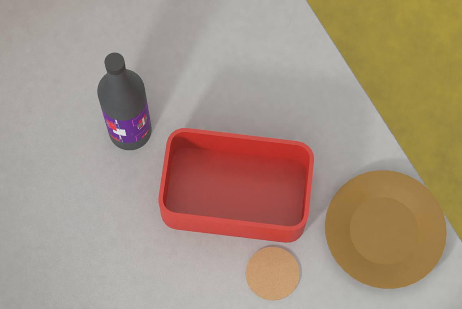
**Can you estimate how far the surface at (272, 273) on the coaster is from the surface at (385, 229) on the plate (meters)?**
It's about 0.21 metres.

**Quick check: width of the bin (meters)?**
Looks like 0.17 metres.

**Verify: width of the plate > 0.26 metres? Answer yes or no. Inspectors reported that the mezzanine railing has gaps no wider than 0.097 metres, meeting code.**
No

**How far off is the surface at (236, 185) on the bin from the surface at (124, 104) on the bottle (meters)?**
About 0.28 metres, straight-line.

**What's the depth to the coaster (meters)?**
About 1.76 metres.

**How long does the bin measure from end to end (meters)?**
close to 0.25 metres

